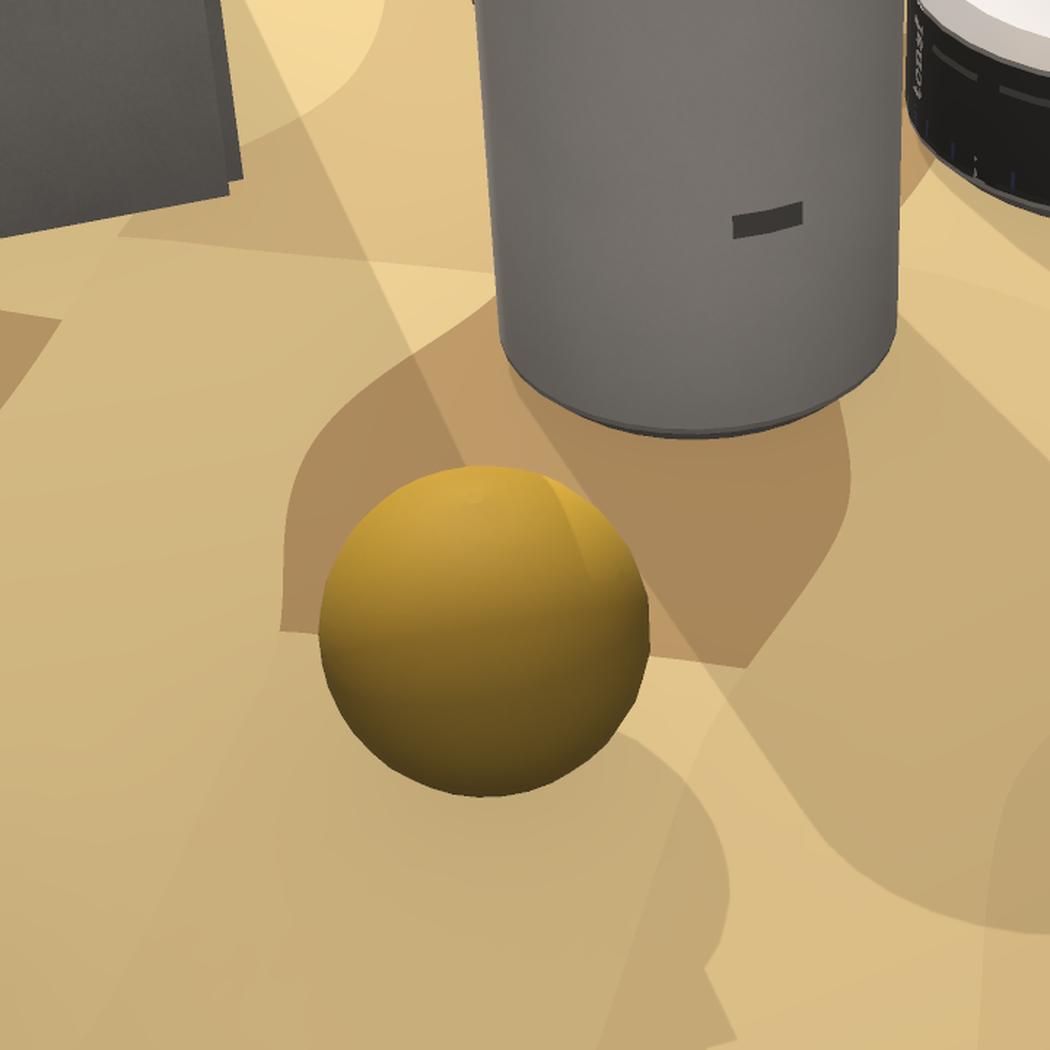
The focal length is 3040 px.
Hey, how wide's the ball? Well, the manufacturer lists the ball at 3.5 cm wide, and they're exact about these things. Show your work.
Real size = 3.5 cm, as given
So the width is 3.5 cm.
